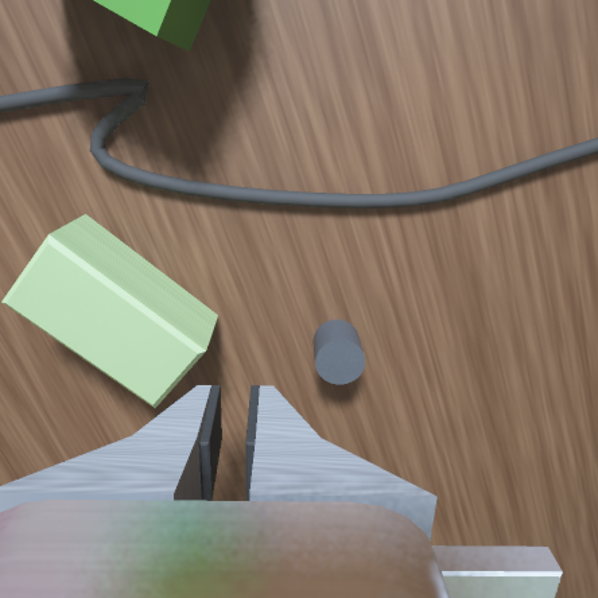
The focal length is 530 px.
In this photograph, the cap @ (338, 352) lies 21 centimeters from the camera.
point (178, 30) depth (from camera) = 16 centimeters
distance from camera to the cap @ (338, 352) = 21 centimeters
